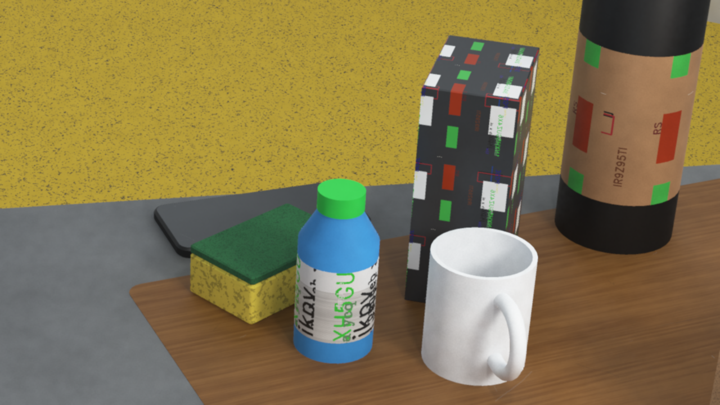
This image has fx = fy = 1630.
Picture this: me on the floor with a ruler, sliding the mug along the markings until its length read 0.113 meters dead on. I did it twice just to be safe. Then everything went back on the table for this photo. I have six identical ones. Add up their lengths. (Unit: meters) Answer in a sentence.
That would be 0.678 meters.
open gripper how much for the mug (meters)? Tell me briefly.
0.073 meters
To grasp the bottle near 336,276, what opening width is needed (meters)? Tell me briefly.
0.056 meters
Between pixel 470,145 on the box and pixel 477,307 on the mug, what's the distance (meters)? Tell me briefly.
Straight line: 0.127 meters.
